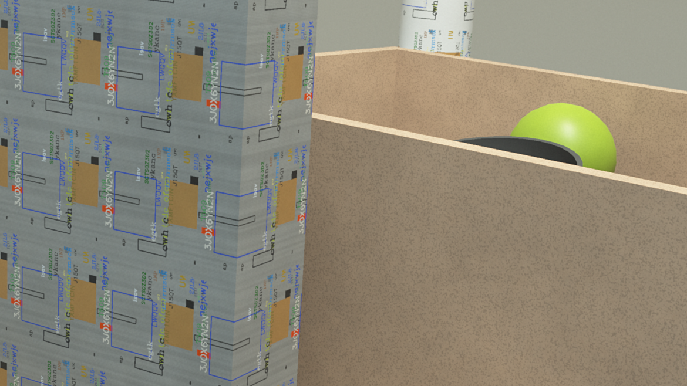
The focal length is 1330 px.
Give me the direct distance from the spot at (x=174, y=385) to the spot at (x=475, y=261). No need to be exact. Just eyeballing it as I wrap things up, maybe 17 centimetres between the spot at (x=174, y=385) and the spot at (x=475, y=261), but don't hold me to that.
15 centimetres.
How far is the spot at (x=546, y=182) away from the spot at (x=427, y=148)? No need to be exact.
7 centimetres.
